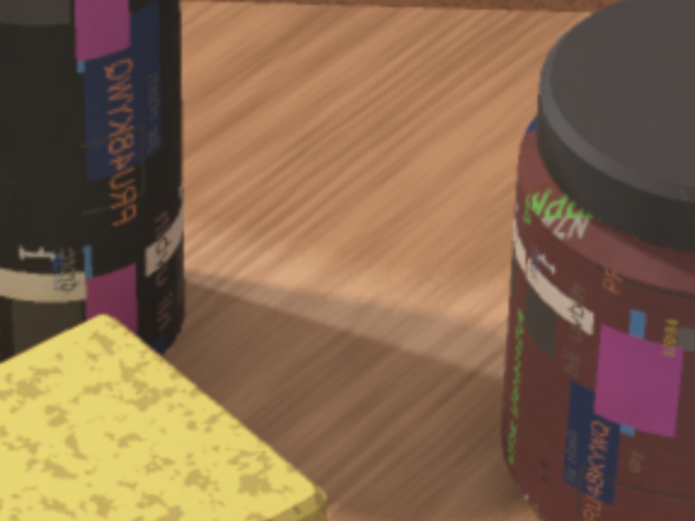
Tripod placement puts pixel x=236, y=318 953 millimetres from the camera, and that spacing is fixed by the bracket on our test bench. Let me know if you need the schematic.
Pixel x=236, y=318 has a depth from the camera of 953 millimetres.
